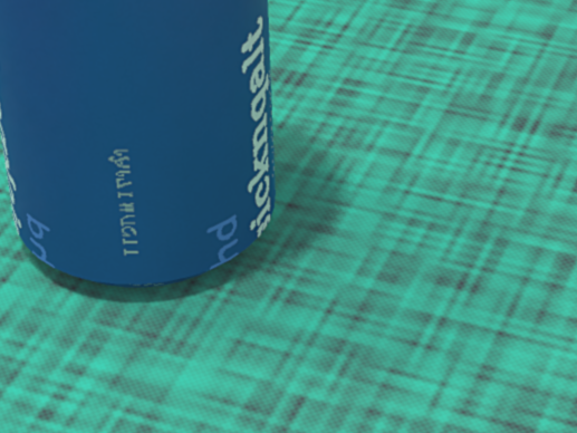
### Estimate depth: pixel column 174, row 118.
381 millimetres

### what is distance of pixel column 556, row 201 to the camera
437 millimetres

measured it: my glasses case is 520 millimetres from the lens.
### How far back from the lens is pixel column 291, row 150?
457 millimetres

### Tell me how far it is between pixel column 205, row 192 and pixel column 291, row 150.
64 millimetres

